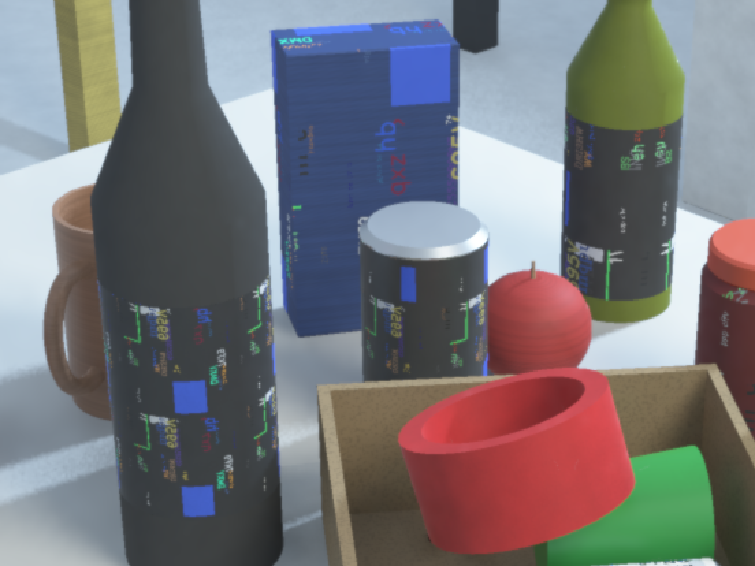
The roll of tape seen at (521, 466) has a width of 9.5 centimeters.
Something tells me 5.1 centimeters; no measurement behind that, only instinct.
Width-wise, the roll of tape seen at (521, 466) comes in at 9.5 centimeters.
